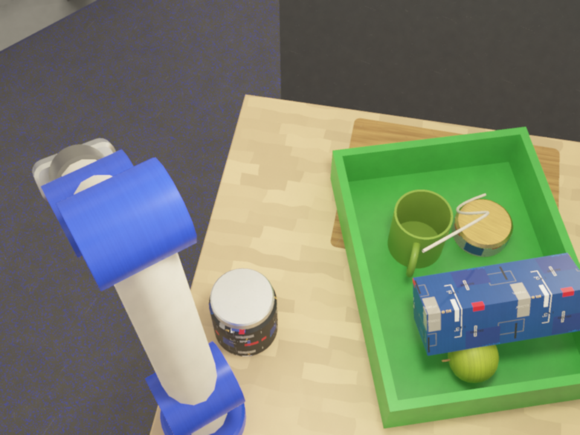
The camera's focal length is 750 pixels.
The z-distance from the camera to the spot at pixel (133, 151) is 2.287 meters.
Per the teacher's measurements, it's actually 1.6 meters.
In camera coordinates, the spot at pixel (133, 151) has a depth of 1.6 meters.
